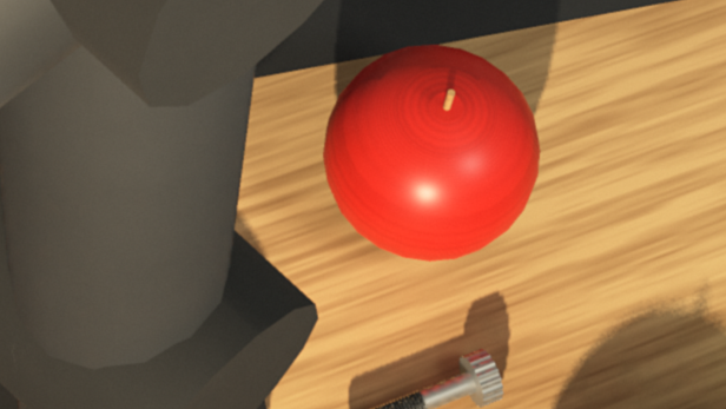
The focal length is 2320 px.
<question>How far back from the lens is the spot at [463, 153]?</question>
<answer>78.1 cm.</answer>
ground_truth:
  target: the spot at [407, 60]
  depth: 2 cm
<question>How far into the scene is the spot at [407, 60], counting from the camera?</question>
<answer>Roughly 79.8 cm. The 2 cm figure must have the wrong number or unit.</answer>
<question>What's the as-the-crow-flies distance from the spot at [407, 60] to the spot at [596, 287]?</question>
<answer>11.4 cm.</answer>
